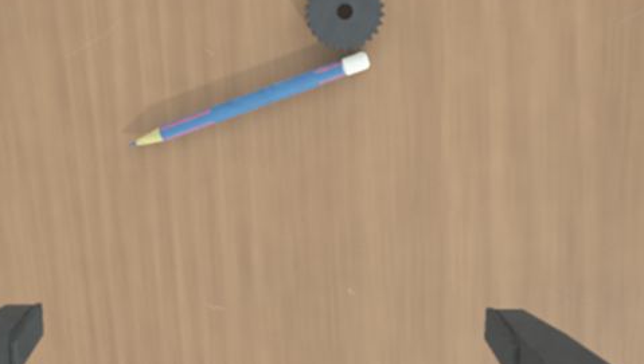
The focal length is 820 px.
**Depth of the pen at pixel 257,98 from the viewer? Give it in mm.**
345

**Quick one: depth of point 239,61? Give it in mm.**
348

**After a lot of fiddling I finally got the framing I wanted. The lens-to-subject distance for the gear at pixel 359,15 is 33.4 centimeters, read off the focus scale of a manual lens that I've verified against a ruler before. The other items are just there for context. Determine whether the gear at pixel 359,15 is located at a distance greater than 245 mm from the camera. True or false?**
true

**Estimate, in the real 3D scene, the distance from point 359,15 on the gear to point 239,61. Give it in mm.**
54

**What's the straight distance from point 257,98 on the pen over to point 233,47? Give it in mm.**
24

